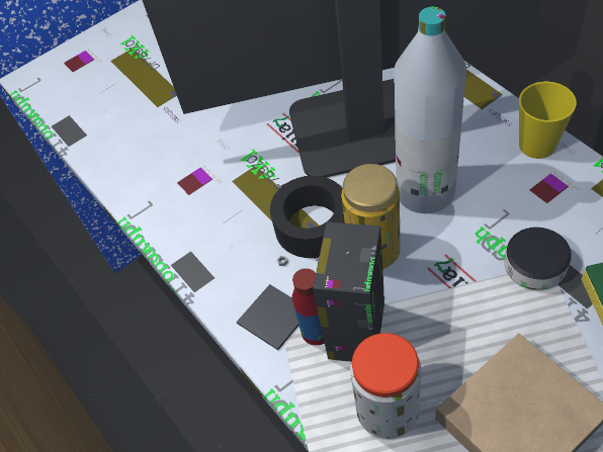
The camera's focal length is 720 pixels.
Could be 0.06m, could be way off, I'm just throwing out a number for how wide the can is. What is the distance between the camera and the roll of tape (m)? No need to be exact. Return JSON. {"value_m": 1.07}
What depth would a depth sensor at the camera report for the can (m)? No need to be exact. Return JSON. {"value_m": 0.97}
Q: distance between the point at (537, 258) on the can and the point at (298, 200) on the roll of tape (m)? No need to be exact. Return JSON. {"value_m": 0.35}
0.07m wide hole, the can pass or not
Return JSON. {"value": false}
